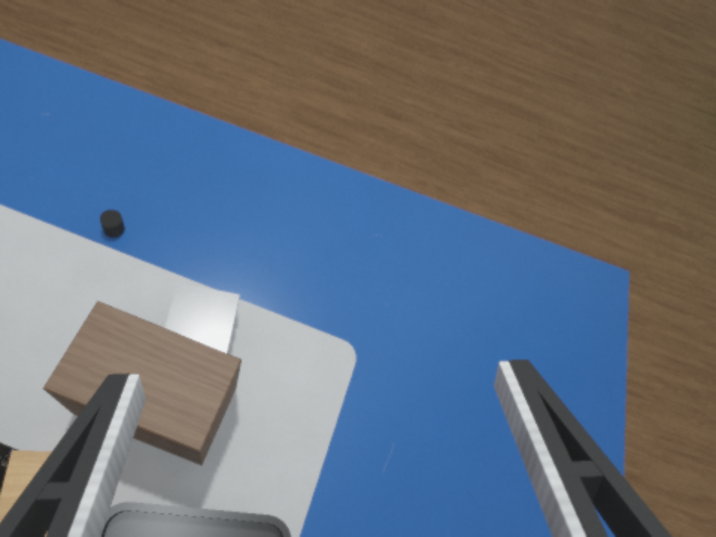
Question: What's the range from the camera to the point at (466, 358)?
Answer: 44.2 cm

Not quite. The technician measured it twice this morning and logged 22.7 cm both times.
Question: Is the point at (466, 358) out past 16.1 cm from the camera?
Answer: Yep

